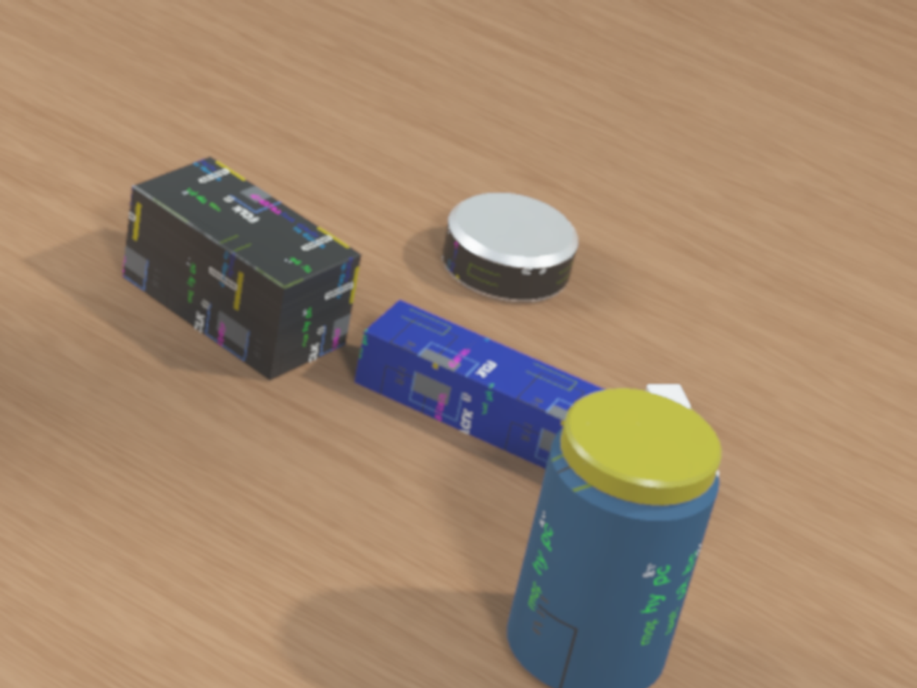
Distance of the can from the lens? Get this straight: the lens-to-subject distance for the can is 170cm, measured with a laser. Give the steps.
Distance from the camera ≈ 170.0 cm (from the question)
So the depth is 170.0 cm.
